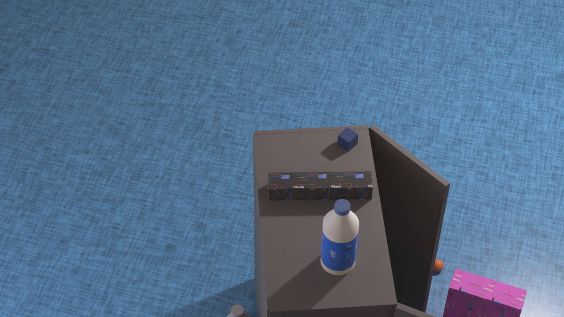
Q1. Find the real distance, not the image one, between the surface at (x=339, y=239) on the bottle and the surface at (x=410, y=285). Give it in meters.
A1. 0.64 m.

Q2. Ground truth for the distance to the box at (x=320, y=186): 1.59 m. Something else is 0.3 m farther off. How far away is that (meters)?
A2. 1.89 m.

